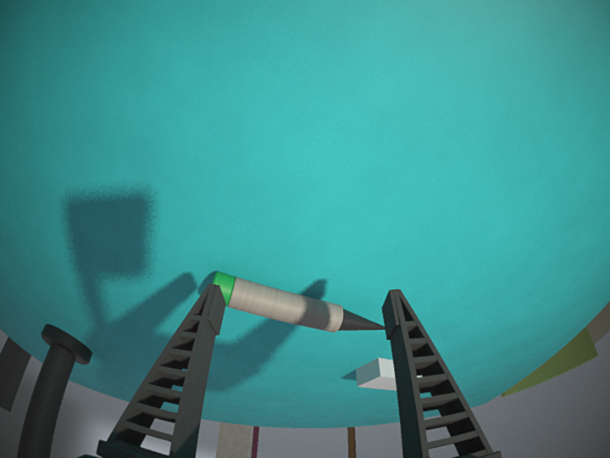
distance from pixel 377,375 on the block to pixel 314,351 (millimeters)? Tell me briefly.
I'd say 65 mm.
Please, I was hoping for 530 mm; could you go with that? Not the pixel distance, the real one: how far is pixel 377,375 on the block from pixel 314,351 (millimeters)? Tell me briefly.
Approximately 65 mm.
